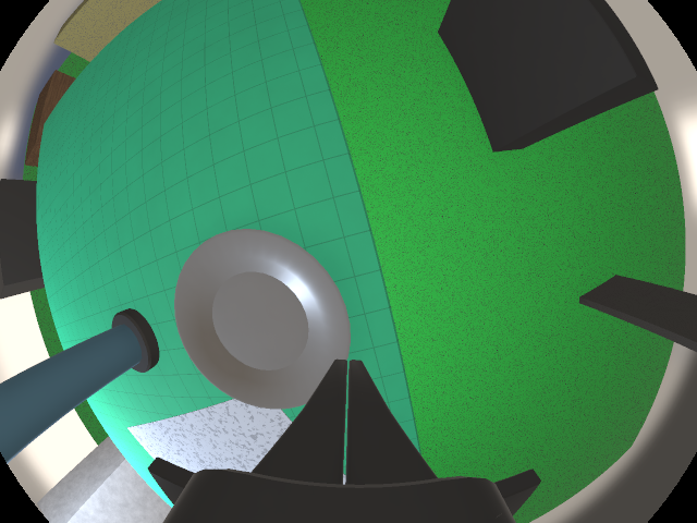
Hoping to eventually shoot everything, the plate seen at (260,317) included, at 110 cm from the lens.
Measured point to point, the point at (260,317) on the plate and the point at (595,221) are 188.8 cm apart.
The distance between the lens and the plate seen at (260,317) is 22.7 cm.
